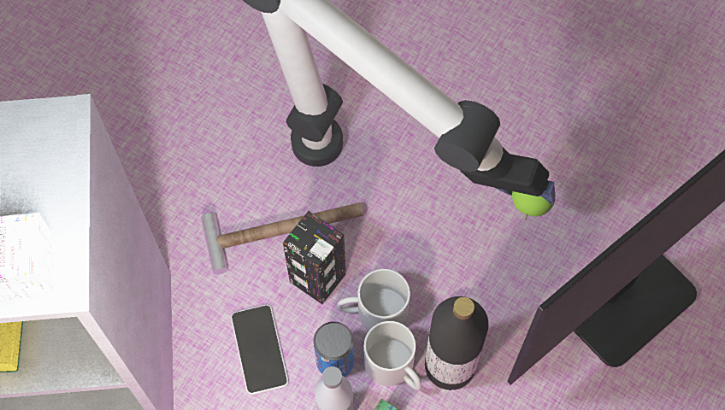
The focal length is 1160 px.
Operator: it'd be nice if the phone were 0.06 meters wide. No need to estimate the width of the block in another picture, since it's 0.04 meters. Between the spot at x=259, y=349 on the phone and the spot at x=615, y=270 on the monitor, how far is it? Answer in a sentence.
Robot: Measured point to point, the spot at x=615, y=270 on the monitor and the spot at x=259, y=349 on the phone are 0.65 meters apart.
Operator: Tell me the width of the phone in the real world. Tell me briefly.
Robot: The phone measures 0.07 meters across.
